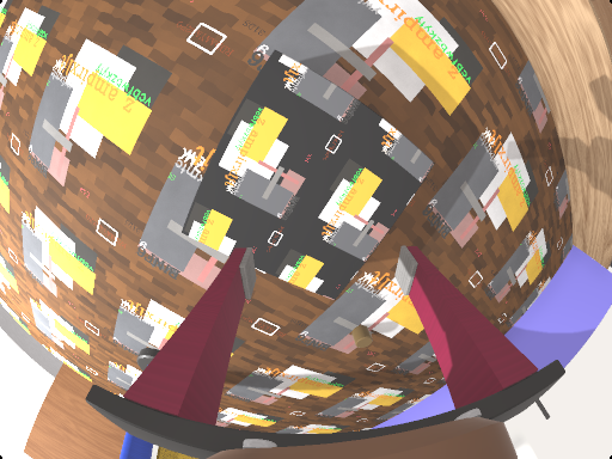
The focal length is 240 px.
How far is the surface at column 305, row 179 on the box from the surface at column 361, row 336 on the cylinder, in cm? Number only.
24.4

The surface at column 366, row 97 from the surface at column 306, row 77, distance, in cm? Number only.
8.6

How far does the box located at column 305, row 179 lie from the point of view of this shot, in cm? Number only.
16.8

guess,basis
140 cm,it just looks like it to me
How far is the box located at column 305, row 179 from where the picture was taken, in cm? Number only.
16.8

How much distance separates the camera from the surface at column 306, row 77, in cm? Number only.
13.7

